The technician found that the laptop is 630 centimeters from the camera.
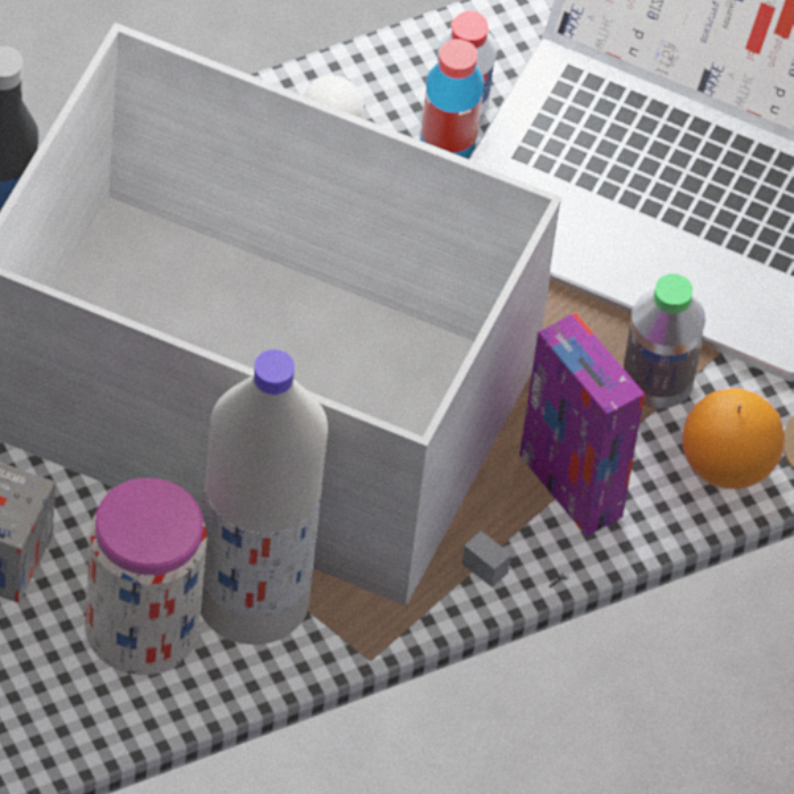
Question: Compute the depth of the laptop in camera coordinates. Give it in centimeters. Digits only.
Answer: 630

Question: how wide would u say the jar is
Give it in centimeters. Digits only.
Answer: 10

